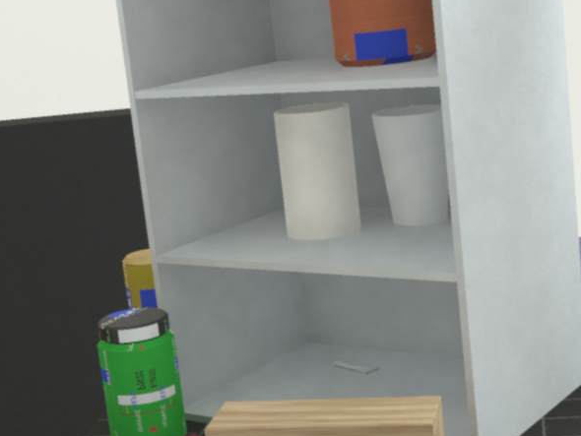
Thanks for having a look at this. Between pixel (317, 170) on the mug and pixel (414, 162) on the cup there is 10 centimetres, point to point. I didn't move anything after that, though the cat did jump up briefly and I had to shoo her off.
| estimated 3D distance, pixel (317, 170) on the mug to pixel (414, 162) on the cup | 10 centimetres. |
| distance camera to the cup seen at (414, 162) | 127 centimetres. |
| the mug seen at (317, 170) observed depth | 126 centimetres. |
